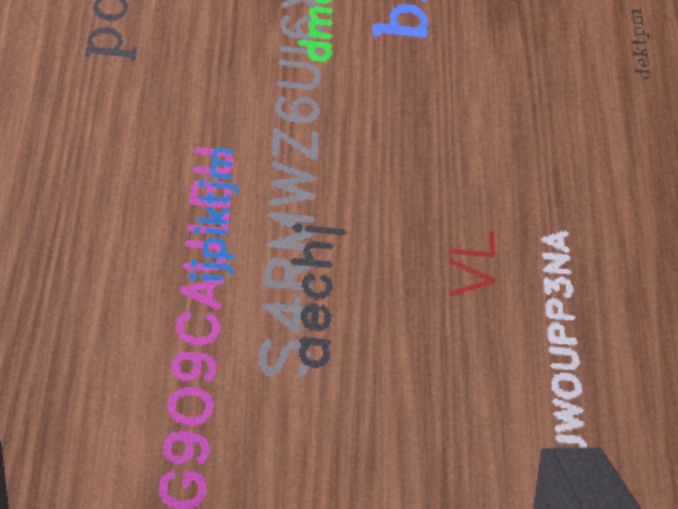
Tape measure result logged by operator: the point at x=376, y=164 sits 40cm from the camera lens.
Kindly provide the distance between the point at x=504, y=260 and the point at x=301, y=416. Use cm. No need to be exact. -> 12
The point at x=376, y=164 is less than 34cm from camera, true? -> no
